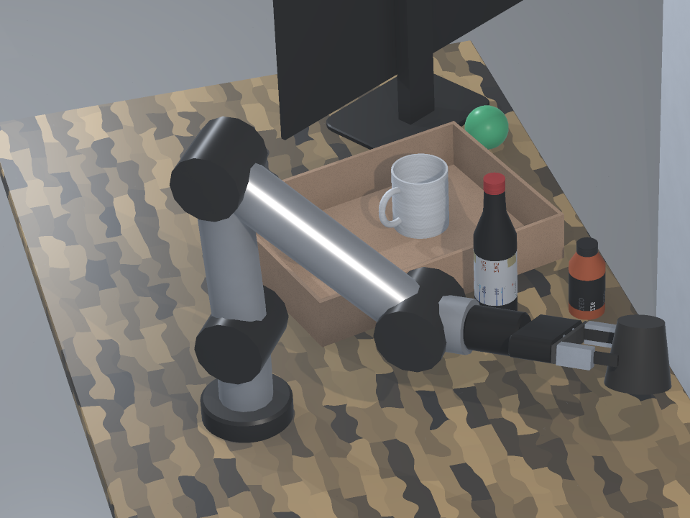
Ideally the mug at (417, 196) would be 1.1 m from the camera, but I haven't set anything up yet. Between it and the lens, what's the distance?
approximately 4.37 m

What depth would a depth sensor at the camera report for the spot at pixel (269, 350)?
approximately 3.98 m

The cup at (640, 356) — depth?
approximately 3.78 m

